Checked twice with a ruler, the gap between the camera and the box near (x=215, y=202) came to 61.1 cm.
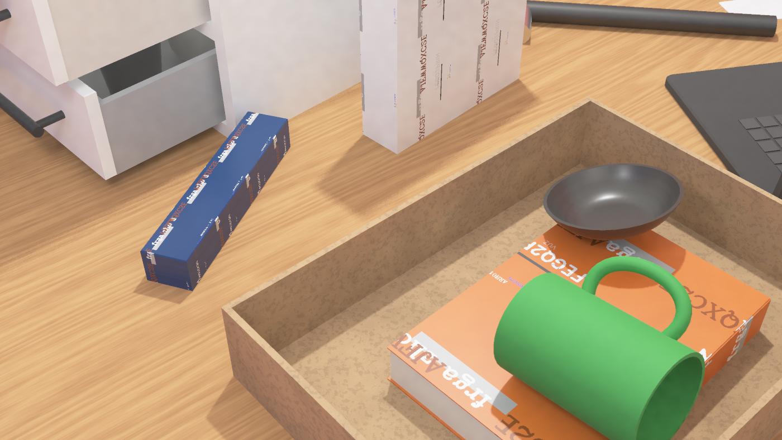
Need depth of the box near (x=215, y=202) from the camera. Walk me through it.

Distance from the camera = 61.1 cm (your figure)
Answer: 61.1 cm
